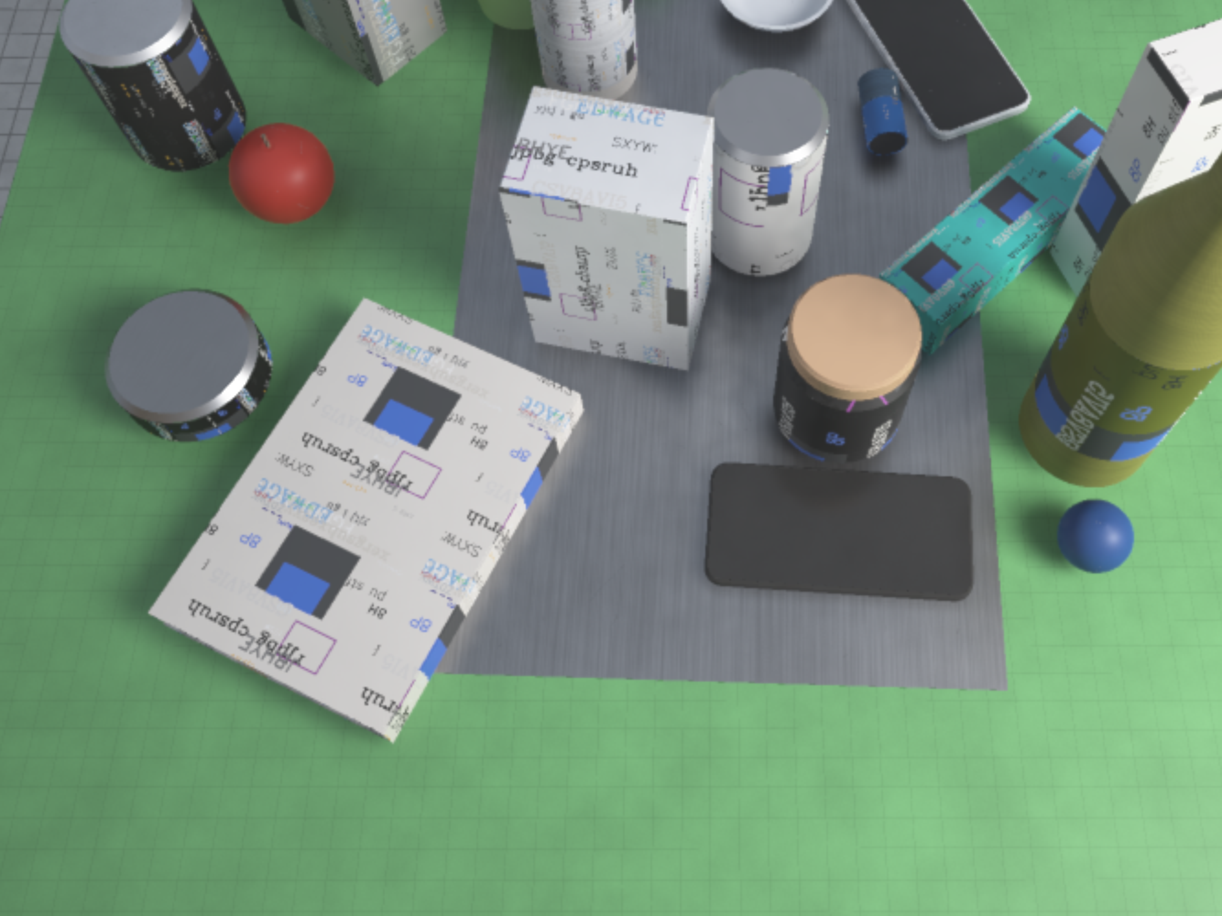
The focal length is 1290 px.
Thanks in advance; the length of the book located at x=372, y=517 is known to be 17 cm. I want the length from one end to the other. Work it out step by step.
Actual span ~ 17.0 cm (from the question)
There's nothing to calculate: the length is 17.0 cm.
